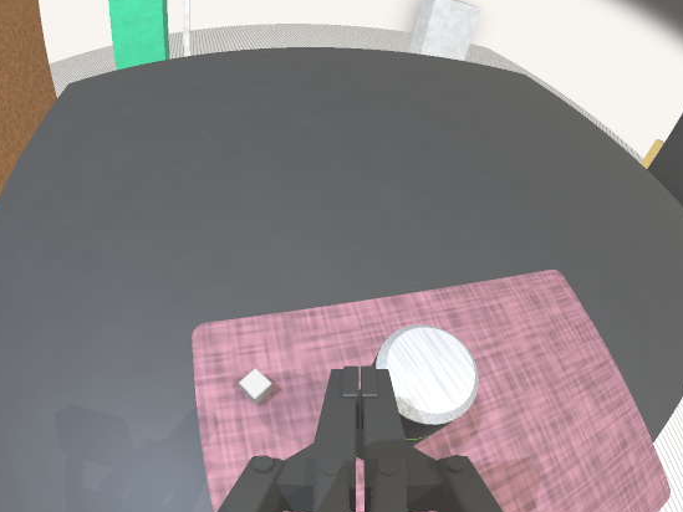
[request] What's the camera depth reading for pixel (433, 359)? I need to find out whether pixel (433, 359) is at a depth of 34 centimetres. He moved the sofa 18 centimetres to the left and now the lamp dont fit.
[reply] 15.5 centimetres
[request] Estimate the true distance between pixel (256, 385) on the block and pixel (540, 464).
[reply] 26.1 centimetres
